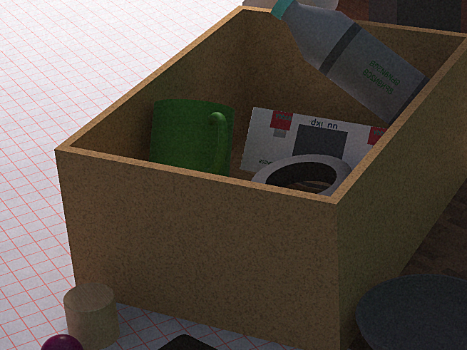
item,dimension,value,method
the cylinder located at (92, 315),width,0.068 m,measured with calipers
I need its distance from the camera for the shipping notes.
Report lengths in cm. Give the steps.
True size: about 6.8 cm (your figure)
Endpoints: (66, 320), (116, 312)
Size in the image = sqrt((116 - 66)^2 + (320 - 312)^2) = 51 px
Focal length: about 1240 px
Depth = focal length * true size / size in the image = 1240 * 6.8 / 51 = 165.3 cm
